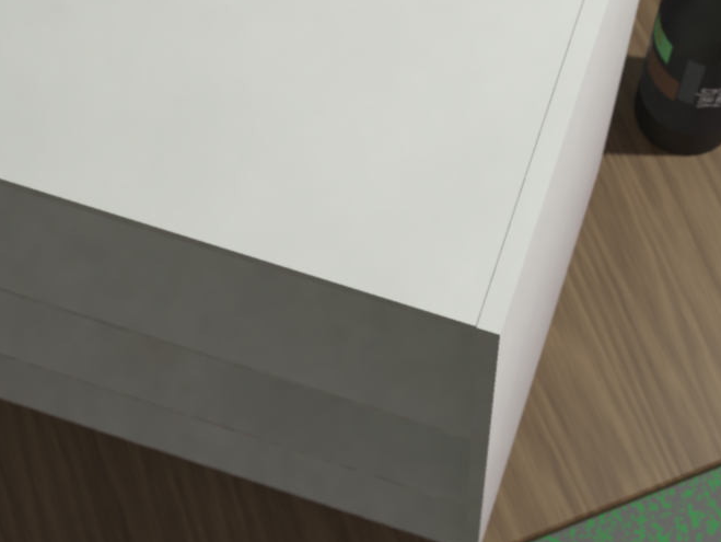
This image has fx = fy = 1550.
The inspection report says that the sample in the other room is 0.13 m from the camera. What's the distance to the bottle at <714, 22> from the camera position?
Maybe 0.938 m.
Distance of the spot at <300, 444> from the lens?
I'd estimate 0.881 m.
